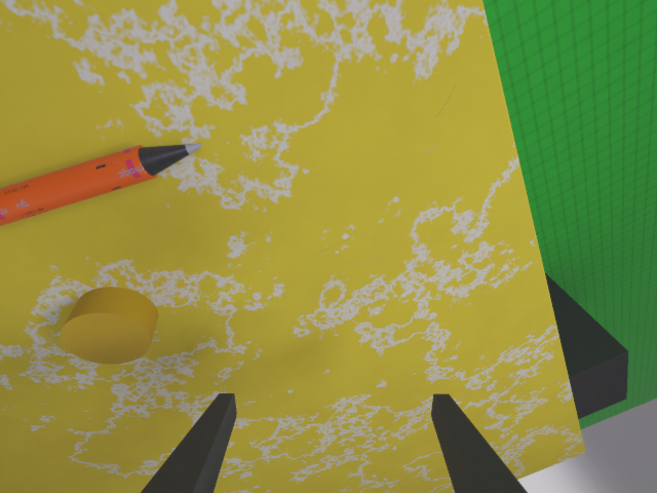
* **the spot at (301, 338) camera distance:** 10.2 inches
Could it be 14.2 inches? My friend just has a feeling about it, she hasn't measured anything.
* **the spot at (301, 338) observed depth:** 10.2 inches
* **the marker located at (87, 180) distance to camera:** 5.7 inches
